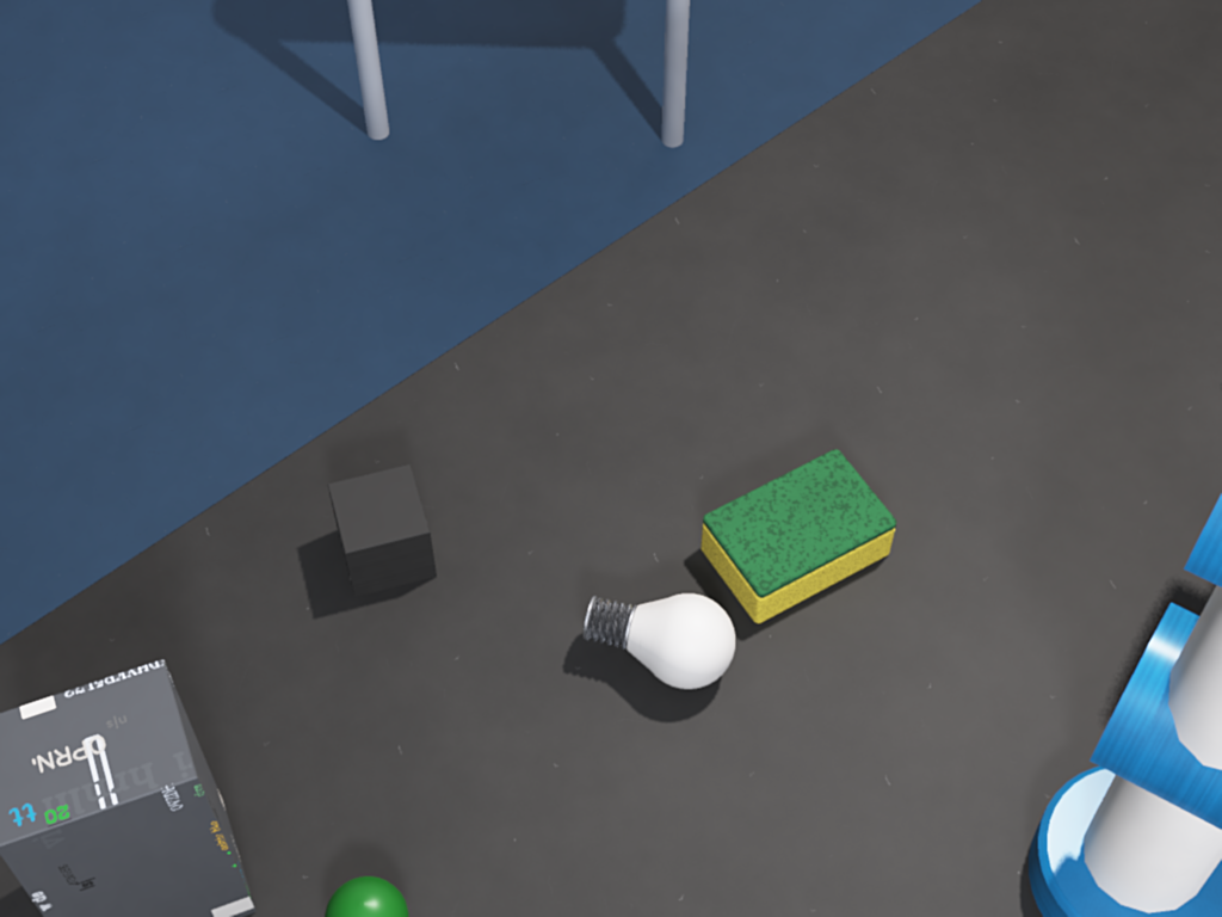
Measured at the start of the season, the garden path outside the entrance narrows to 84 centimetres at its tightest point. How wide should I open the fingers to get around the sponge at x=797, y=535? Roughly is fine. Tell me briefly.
That'd be about 7 centimetres.
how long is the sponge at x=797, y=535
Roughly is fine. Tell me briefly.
Probably 10 centimetres.
